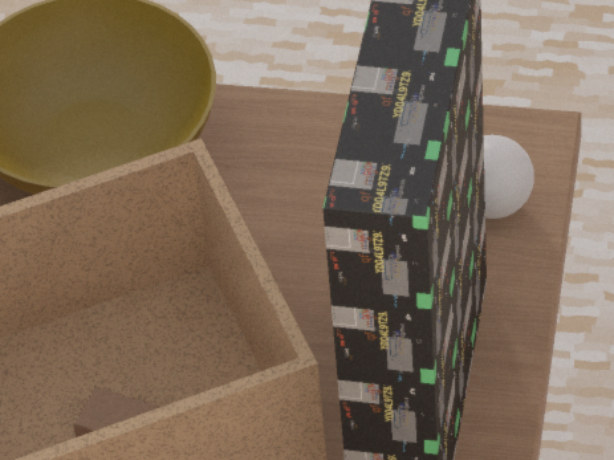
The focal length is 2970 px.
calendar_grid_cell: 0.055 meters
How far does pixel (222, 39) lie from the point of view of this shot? 3.34 meters.
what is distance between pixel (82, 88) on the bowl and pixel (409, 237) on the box 0.53 meters.
